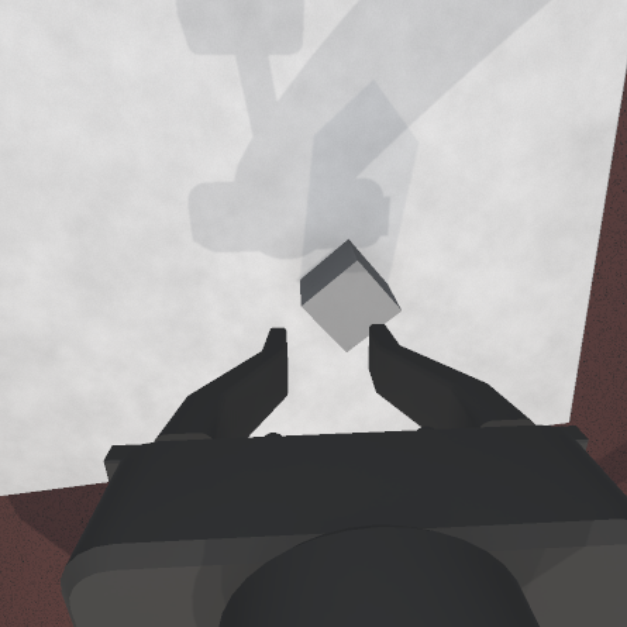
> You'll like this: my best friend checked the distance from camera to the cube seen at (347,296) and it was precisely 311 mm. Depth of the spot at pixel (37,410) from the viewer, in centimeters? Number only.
40.4
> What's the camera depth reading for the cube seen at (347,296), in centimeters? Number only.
31.1
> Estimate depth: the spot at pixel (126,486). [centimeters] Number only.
9
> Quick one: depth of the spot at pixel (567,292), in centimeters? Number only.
37.6
